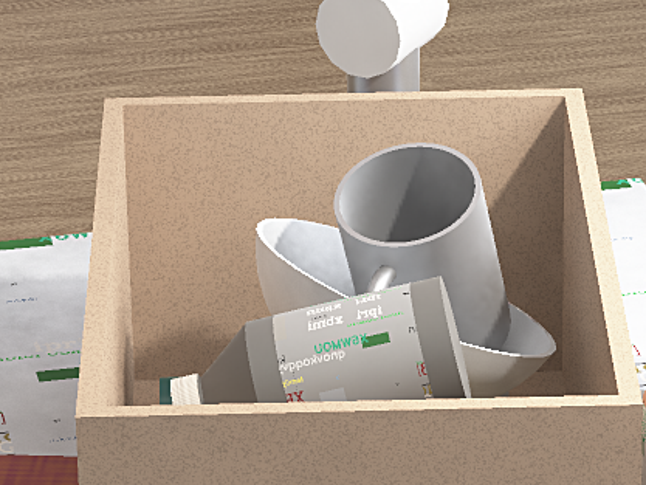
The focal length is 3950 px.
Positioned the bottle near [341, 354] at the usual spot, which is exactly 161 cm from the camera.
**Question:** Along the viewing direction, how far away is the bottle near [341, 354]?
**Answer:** 161 cm

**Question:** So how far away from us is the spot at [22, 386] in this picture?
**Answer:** 189 cm

